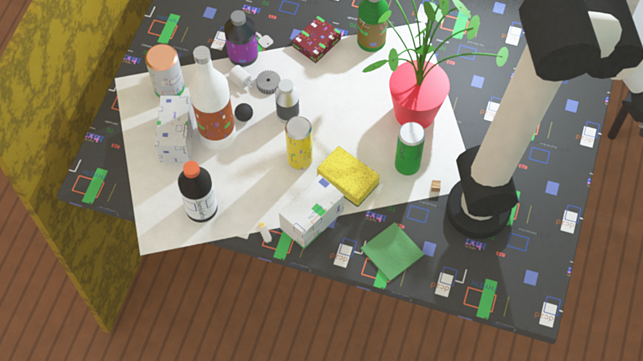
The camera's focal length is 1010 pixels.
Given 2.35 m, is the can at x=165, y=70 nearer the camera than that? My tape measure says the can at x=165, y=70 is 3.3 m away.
No.

